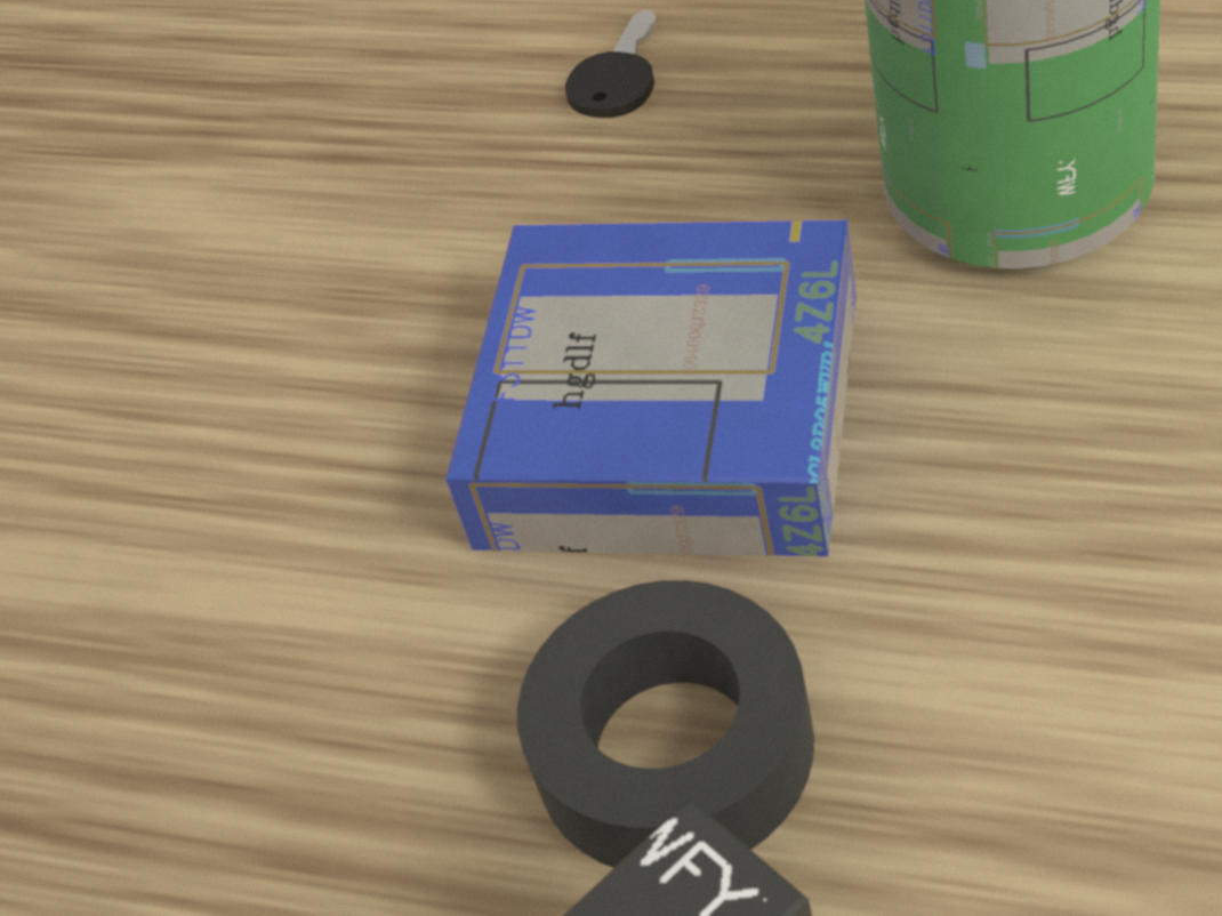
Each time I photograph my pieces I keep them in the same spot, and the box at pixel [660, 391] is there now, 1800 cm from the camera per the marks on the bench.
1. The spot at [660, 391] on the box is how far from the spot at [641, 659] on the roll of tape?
6.2 cm
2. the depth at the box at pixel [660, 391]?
It looks closer to 44.3 cm, so I'd double-check that 1800 cm.
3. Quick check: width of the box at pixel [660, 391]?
8.4 cm
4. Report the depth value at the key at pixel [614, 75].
55.5 cm
